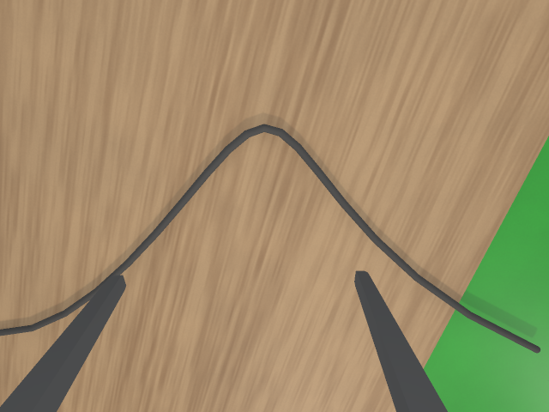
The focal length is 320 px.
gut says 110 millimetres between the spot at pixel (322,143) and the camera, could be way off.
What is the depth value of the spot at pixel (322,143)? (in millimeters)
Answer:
approximately 148 millimetres
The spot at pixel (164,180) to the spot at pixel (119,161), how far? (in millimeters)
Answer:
approximately 23 millimetres
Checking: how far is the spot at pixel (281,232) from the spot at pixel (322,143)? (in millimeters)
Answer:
approximately 49 millimetres
